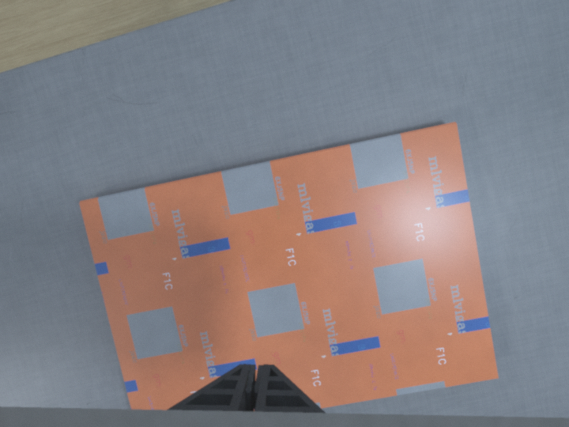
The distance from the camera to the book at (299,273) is 22 cm.
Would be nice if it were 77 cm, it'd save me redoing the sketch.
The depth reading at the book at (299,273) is 22 cm.
